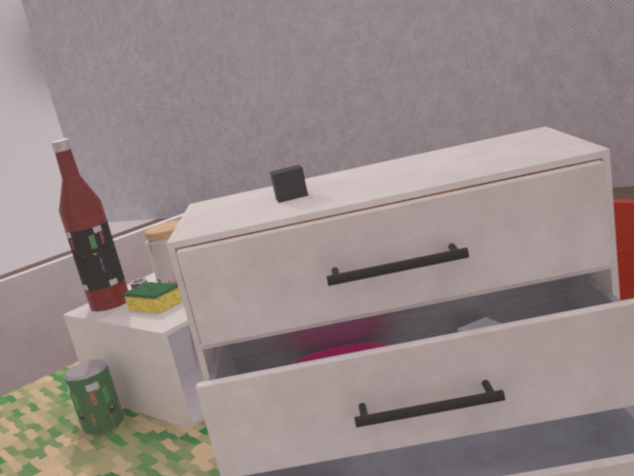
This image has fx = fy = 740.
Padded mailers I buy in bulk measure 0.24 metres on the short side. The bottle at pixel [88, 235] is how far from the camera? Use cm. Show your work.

Real span ≈ 7.3 cm
Endpoints: (65, 230), (106, 217)
Span in the image = √((106 − 65)² + (230 − 217)²) = 43 px
Distance from the camera = focal length × real span ÷ span in the image = 740 × 7.3 ÷ 43 = 125.6 cm
